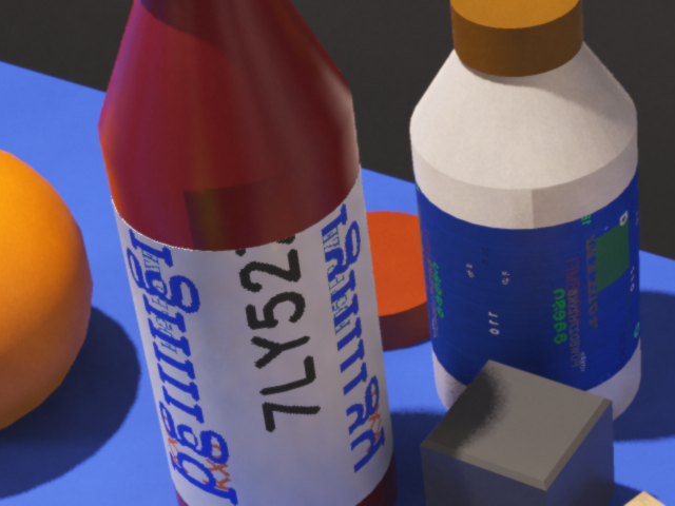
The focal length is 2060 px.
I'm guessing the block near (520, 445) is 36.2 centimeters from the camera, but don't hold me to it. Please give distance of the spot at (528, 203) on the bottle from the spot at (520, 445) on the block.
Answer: 5.6 centimeters
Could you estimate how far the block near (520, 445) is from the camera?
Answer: 47.2 centimeters
